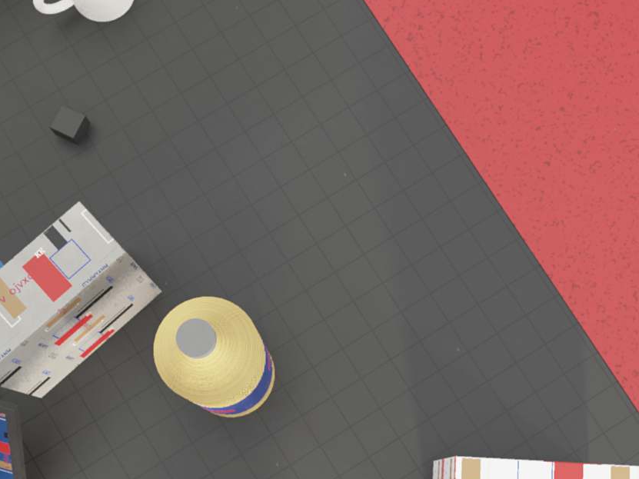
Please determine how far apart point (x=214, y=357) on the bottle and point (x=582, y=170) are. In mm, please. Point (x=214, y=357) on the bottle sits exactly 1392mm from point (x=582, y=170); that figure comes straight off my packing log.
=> It's 1392 millimeters.
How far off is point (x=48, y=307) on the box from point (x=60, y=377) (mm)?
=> It comes to 209 millimeters.
